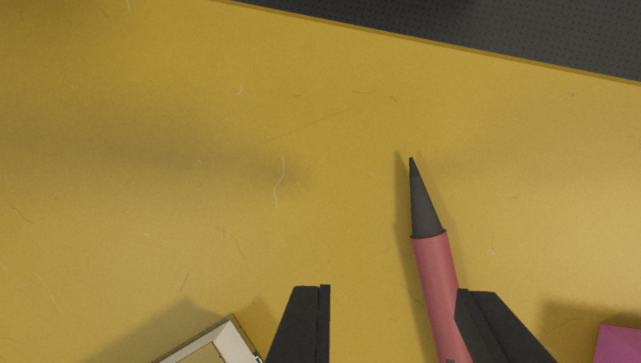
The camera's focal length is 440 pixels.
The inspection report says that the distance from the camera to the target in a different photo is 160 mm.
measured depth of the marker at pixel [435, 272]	145 mm
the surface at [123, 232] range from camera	167 mm
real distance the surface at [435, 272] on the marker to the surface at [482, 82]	66 mm
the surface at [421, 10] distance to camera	843 mm
